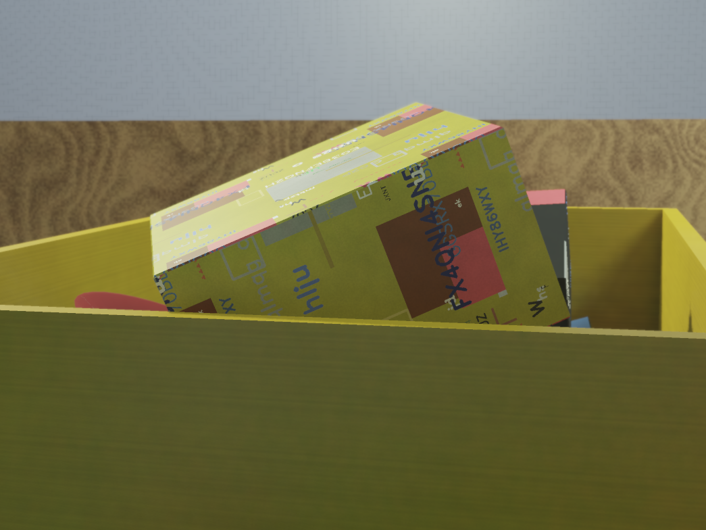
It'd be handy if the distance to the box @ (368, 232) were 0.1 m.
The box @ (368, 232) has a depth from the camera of 0.45 m.
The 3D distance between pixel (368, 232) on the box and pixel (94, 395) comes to 0.124 m.
